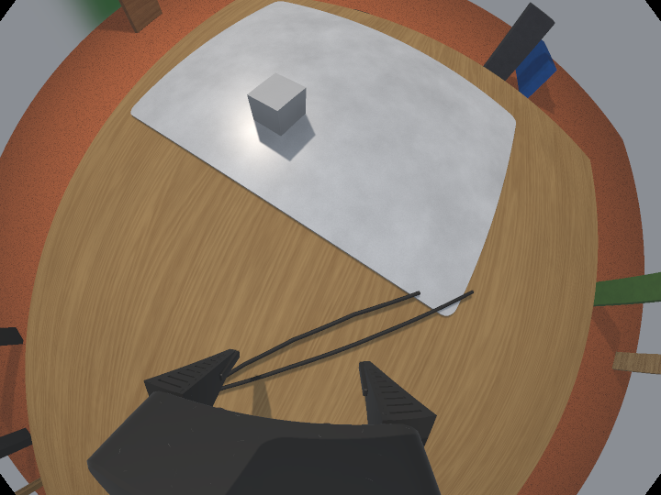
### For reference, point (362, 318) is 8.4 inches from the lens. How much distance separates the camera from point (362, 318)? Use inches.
8.4 inches

